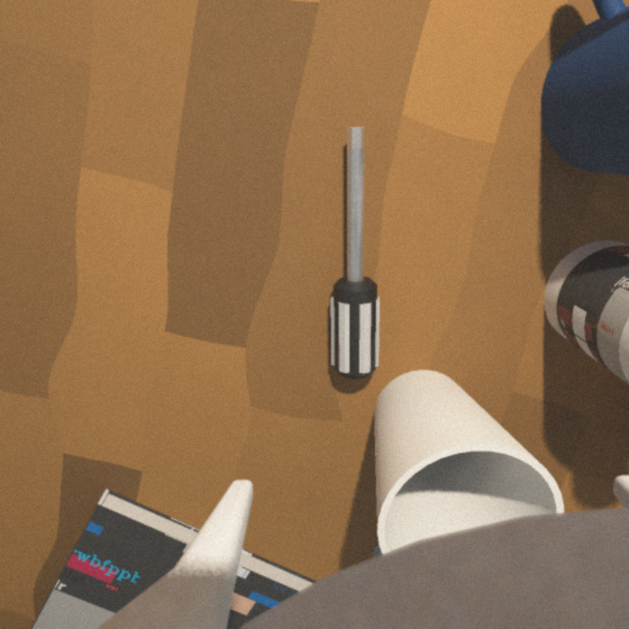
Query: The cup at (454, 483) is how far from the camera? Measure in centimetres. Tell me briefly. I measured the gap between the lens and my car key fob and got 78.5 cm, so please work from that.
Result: Roughly 28.9 cm.
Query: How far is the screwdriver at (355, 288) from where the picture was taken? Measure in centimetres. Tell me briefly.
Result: Around 26.5 cm.
